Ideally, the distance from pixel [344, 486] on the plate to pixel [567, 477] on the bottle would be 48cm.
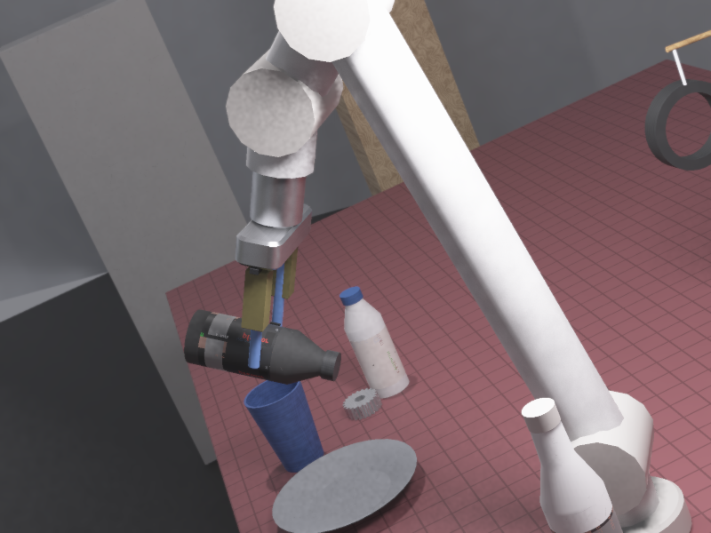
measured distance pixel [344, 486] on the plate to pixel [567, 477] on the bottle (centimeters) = 53.1
